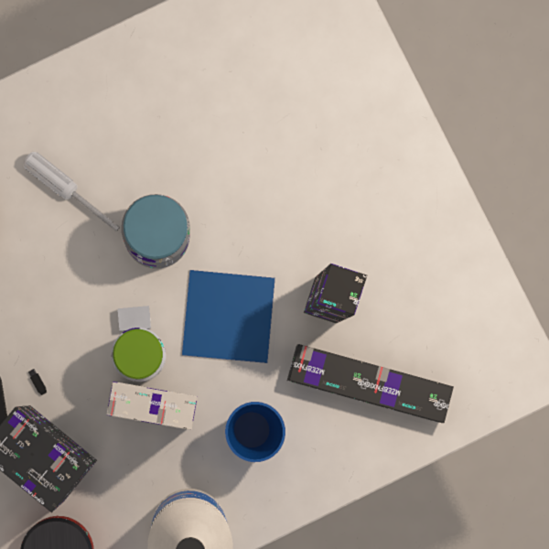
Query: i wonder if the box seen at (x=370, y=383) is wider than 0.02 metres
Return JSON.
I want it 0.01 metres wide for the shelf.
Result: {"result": true}
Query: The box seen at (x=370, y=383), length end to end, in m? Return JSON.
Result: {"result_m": 0.19}
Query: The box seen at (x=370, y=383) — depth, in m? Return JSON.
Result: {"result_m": 1.73}
